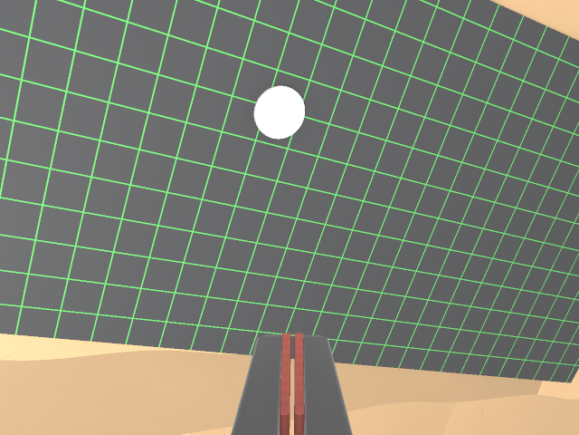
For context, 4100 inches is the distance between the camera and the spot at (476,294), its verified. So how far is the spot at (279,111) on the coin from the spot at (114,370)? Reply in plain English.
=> About 6.1 inches.
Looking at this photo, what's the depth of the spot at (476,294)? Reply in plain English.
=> I think there's been a mix-up: it looks like 13.9 inches, not 4100 inches.
